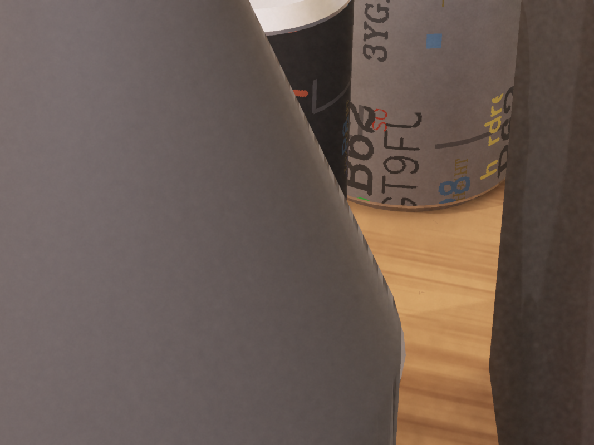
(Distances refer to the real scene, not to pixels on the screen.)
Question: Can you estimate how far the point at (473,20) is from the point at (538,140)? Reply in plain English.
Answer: Estimated: 138 millimeters.

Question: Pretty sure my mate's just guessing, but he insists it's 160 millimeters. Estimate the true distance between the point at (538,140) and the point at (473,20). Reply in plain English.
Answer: 138 millimeters or so.

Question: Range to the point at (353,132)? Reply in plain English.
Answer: 611 millimeters.

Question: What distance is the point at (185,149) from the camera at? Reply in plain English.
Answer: 224 millimeters.

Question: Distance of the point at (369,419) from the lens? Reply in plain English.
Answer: 245 millimeters from the camera.

